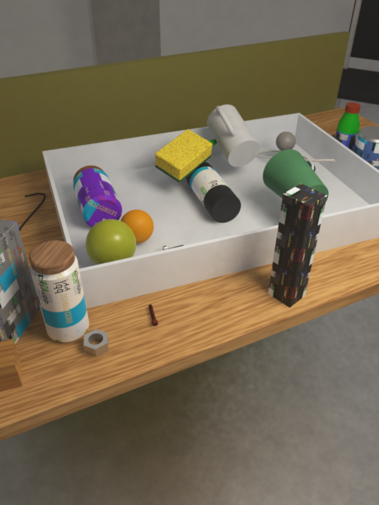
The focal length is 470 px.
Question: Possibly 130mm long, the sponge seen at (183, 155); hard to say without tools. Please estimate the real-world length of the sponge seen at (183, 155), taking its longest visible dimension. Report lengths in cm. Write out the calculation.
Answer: Depth ≈ 93.2 cm
Endpoints: (162, 171), (203, 138)
Size in the image = sqrt((203 - 162)^2 + (171 - 138)^2) = 53 px
Actual size = depth * size in the image / focal length = 93.2 * 53 / 470 = 10.5 cm
